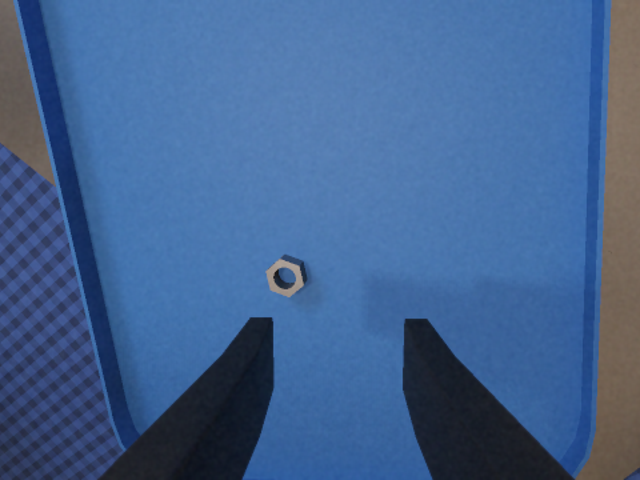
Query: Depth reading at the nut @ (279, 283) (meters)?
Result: 0.224m
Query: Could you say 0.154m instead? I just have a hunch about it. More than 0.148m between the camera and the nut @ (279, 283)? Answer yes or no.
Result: Yes
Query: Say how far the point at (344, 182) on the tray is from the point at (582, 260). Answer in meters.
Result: 0.106m
